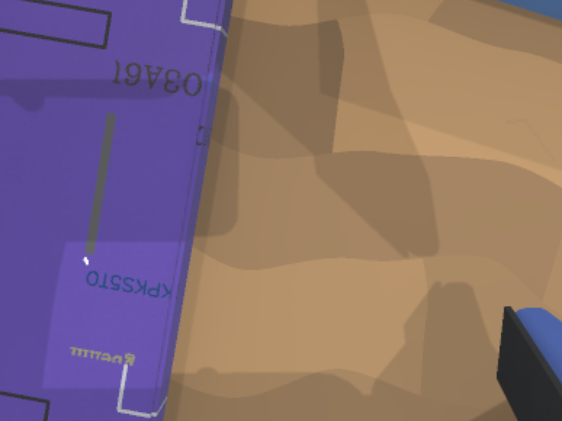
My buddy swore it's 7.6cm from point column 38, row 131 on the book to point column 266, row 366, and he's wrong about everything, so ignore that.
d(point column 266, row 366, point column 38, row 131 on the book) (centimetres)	6.7
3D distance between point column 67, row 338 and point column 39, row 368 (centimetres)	0.8
